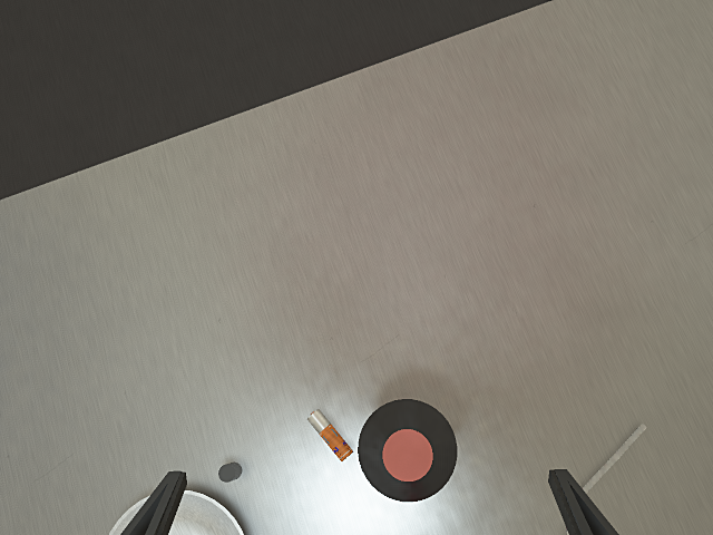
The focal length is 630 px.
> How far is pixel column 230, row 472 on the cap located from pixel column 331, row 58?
roughly 116.2 cm
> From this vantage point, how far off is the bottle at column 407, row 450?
roughly 37.8 cm
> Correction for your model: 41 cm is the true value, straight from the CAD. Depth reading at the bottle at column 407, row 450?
41 cm
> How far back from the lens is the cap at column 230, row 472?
roughly 60.7 cm
